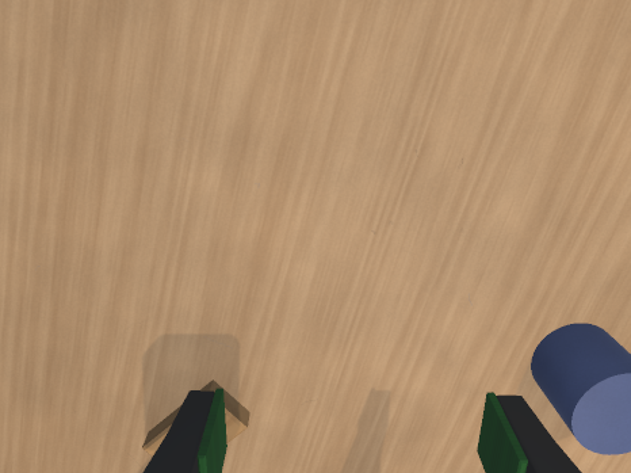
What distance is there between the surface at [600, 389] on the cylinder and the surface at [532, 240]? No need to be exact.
Approx. 0.05m.
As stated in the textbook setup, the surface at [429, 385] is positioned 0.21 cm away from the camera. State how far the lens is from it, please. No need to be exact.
It looks closer to 0.21m, so I'd double-check that 0.21 cm.
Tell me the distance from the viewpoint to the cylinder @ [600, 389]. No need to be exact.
Approx. 0.17m.
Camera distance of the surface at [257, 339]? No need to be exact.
Approx. 0.2m.
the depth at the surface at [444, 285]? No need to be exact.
Approx. 0.2m.
